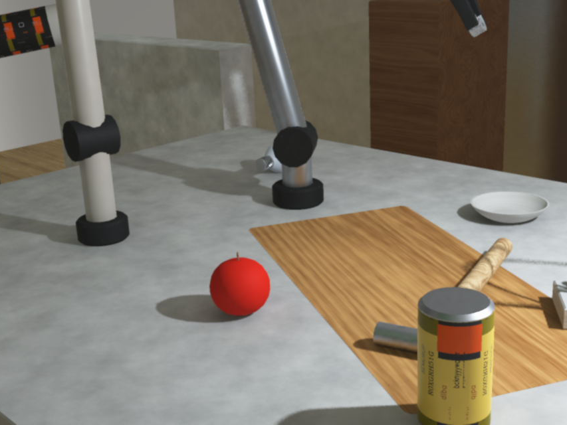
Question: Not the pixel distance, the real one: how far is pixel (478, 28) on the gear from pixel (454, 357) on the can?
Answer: Straight line: 0.713 metres.

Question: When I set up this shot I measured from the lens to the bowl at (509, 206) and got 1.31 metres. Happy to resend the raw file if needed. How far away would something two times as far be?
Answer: It works out to 2.62 metres.

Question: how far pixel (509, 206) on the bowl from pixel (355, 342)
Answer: Straight line: 0.522 metres.

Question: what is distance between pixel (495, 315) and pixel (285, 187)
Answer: 0.512 metres

